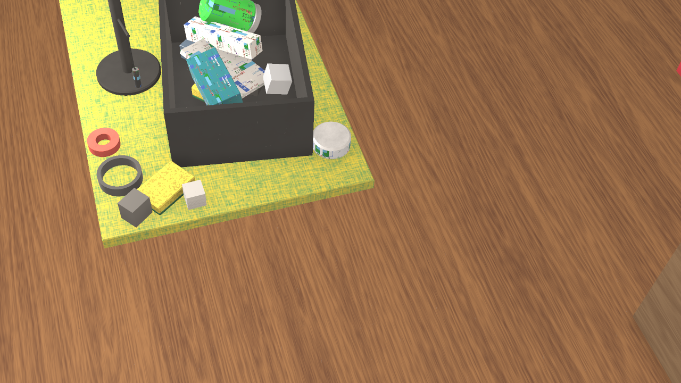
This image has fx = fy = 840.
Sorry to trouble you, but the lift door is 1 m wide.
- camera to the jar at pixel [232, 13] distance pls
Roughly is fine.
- approx. 1.9 m
